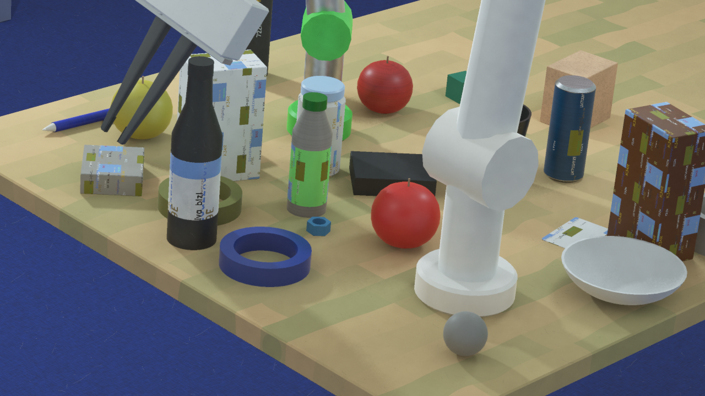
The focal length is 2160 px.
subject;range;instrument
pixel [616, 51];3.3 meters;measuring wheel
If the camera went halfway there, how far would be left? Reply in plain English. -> That comes to 1.65 meters.
